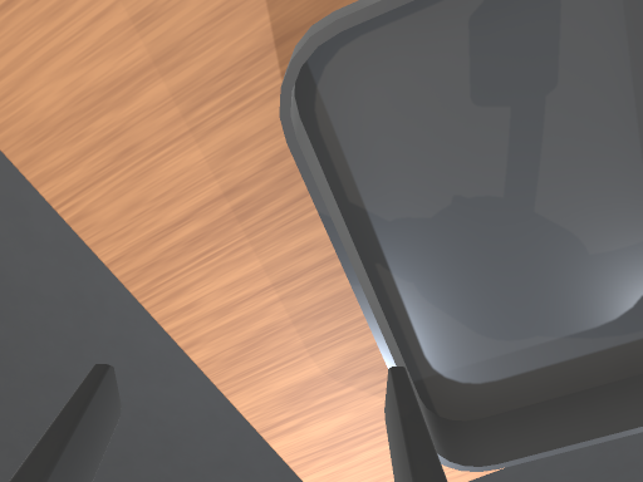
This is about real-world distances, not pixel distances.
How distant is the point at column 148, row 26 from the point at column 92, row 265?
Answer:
91.8 cm.
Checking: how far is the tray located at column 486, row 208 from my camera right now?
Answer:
31.8 cm.
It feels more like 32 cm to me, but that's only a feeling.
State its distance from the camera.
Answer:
31.8 cm.
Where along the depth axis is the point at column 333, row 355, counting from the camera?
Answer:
37.5 cm.
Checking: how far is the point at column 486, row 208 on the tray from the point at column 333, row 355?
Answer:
14.8 cm.
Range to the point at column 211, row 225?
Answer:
32.6 cm.
